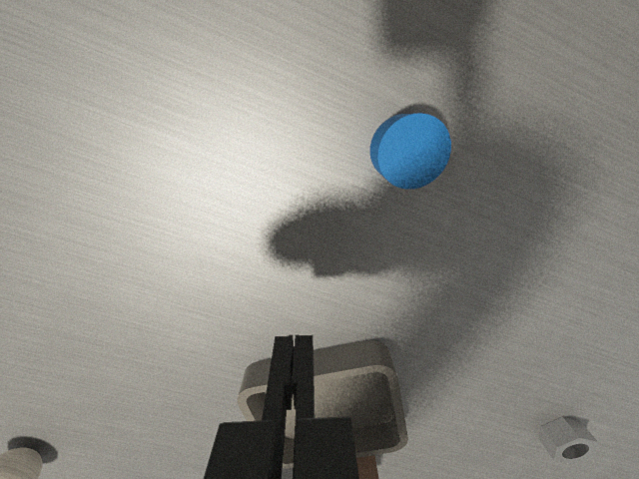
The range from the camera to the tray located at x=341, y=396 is 21 cm.
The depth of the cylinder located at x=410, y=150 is 12 cm.
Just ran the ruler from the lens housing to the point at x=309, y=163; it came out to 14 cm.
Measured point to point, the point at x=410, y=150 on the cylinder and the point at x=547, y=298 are 14 cm apart.
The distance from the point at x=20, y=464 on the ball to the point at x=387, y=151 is 35 cm.
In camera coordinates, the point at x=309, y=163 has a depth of 14 cm.
